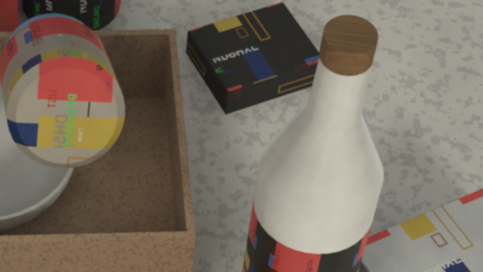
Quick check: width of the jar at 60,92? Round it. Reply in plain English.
For the jar at 60,92, the width is 8 cm.
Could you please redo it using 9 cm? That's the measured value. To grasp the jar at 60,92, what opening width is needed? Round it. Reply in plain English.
Edge to edge, the jar at 60,92 spans 9 cm.
